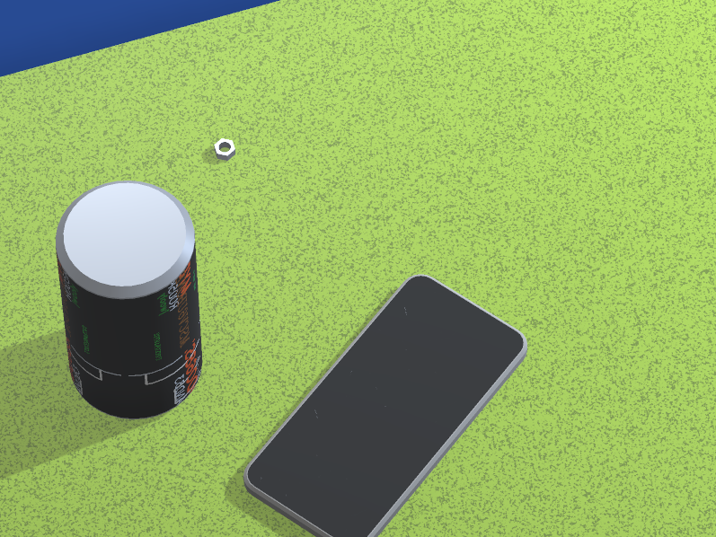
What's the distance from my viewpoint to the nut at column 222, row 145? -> Approximately 7 feet
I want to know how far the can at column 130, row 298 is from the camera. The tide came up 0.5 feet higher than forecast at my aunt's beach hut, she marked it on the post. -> Approximately 6.4 feet
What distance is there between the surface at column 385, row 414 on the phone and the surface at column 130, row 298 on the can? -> Approximately 0.5 feet
